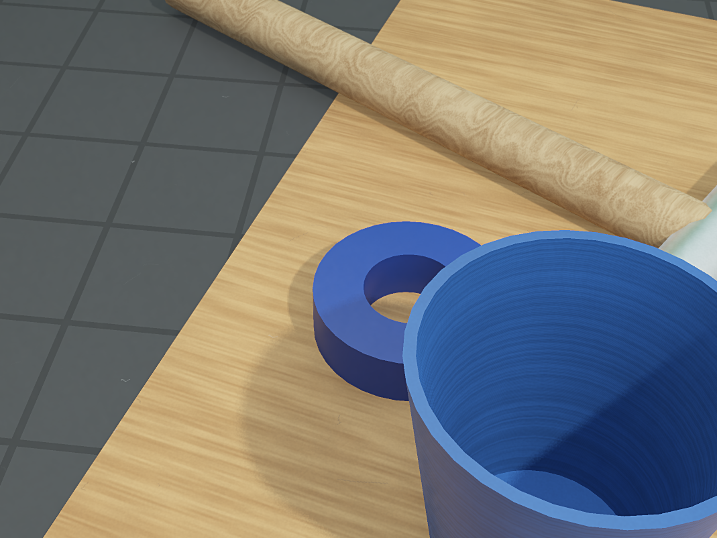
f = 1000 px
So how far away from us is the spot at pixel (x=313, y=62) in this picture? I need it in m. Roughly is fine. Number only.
0.43
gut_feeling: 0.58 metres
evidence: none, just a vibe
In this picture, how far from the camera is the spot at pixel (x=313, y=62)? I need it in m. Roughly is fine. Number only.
0.43
